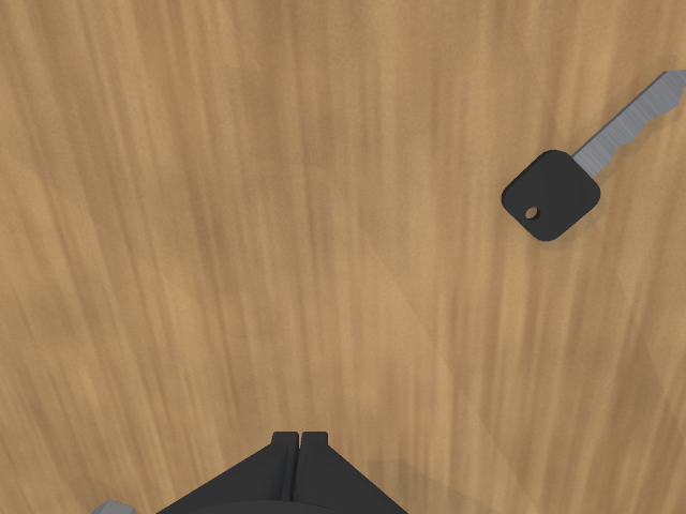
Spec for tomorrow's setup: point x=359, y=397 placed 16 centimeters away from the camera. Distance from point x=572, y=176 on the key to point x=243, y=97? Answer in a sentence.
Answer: The segment joining point x=572, y=176 on the key and point x=243, y=97 has a length of 9 centimeters.
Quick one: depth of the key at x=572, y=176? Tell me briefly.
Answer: The key at x=572, y=176 sits 11 centimeters from the camera.
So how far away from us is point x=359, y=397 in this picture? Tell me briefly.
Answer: The range from the camera to point x=359, y=397 is 14 centimeters.
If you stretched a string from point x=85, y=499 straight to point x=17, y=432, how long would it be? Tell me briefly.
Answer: The distance from point x=85, y=499 to point x=17, y=432 is 4 centimeters.
